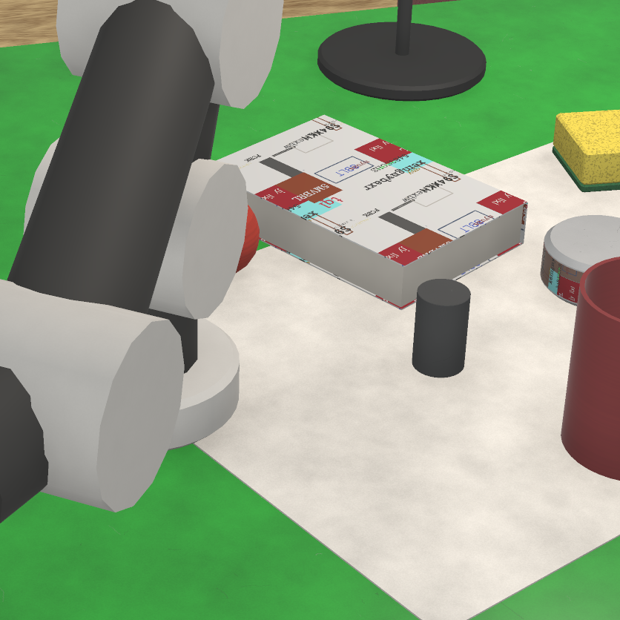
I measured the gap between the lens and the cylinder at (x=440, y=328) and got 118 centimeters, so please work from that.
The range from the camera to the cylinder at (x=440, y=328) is 118 centimeters.
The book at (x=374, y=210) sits 132 centimeters from the camera.
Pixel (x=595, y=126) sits 146 centimeters from the camera.
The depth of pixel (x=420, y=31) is 167 centimeters.
